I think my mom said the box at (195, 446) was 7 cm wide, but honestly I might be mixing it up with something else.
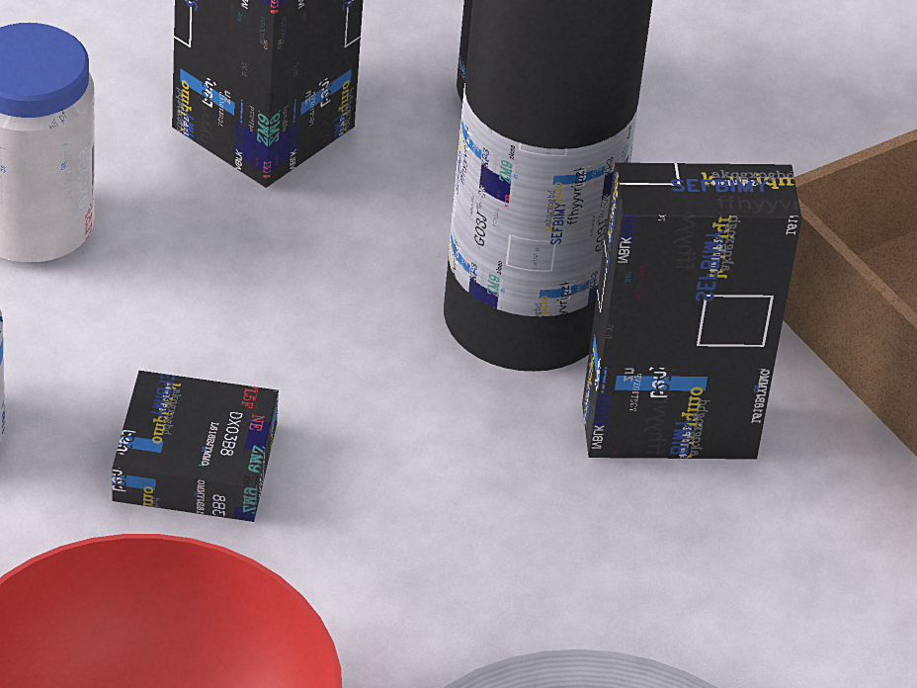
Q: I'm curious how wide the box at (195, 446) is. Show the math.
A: Distance from the camera: about 183.6 cm
Opposite edges: (122, 434), (269, 456)
Span in the image = sqrt((269 - 122)^2 + (456 - 434)^2) = 149 px
Focal length: about 3640 px
Actual span = distance from the camera * span in the image / focal length = 183.6 * 149 / 3640 = 7.5 cm
